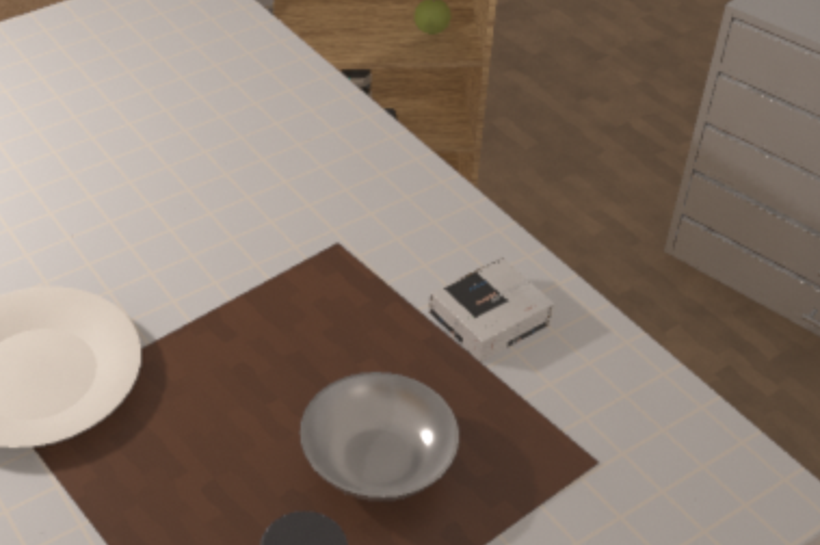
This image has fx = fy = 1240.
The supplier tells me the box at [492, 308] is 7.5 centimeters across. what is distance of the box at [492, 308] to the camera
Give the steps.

True size ≈ 7.5 cm (from the question)
Endpoints: (449, 330), (533, 285)
Size in the image = √((533 − 449)² + (330 − 285)²) = 95 px
Depth = focal length × true size / size in the image = 1240 × 7.5 / 95 = 97.9 cm
